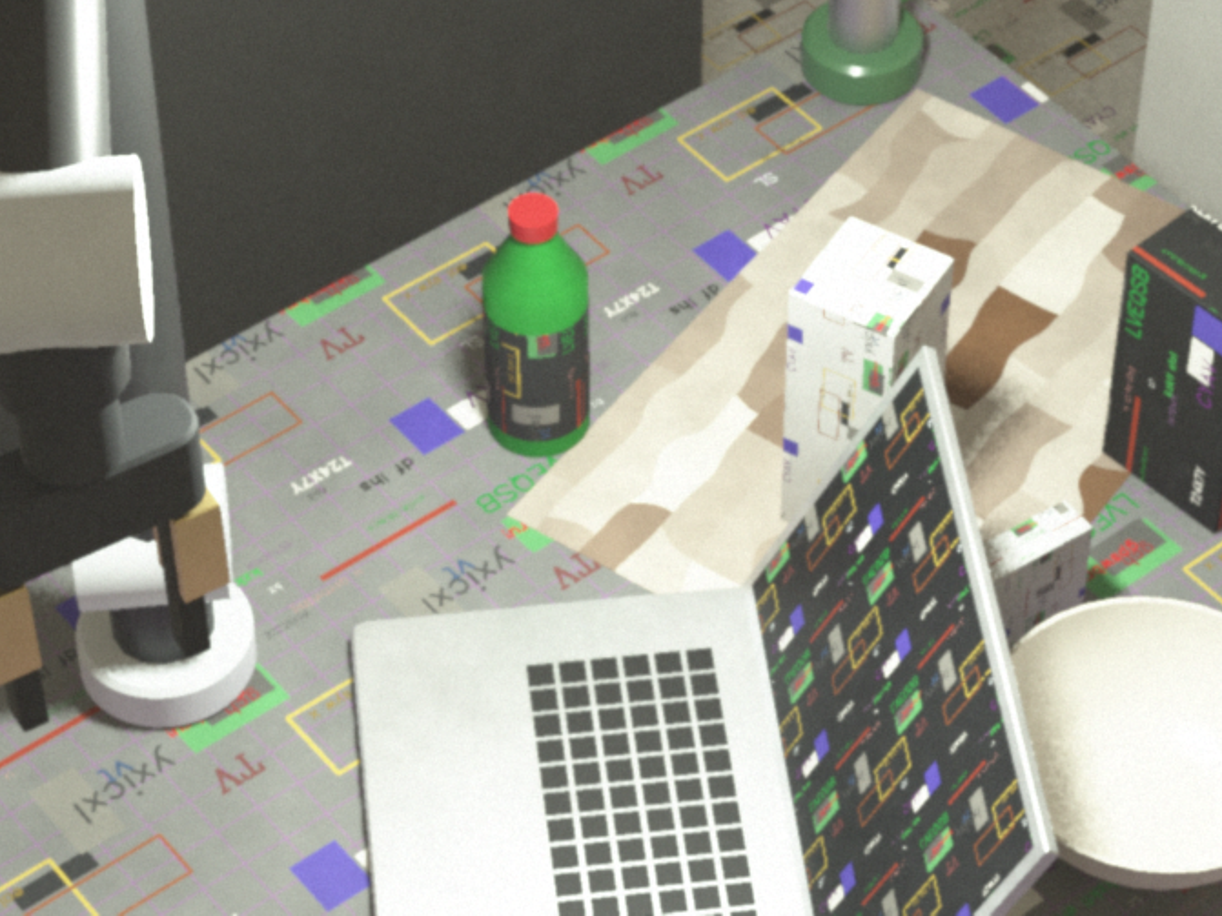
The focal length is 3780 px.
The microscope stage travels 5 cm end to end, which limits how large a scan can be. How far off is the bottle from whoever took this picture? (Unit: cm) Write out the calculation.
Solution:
Physical size ~ 6.4 cm
Edge pixels: (483, 327), (588, 323)
Size in pixels = sqrt((588 - 483)**2 + (327 - 323)**2) = 105 px
Distance from the camera = focal length * physical size / size in pixels = 3780 * 6.4 / 105 = 230.4 cm
